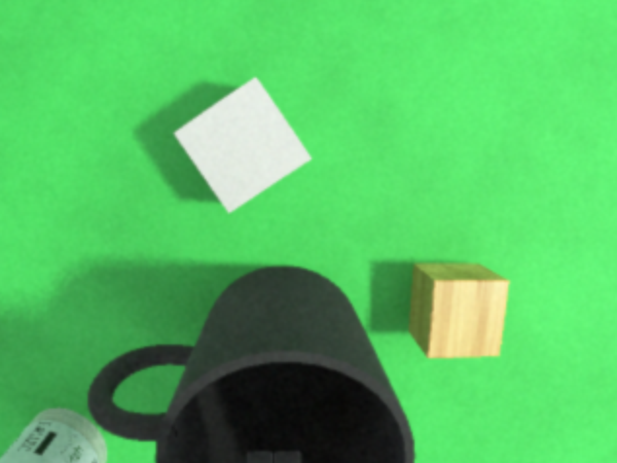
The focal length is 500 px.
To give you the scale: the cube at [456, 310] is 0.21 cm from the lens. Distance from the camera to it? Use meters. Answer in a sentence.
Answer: It looks closer to 0.209 m, so I'd double-check that 0.21 cm.
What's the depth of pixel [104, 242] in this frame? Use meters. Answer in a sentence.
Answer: The depth is 0.231 m.
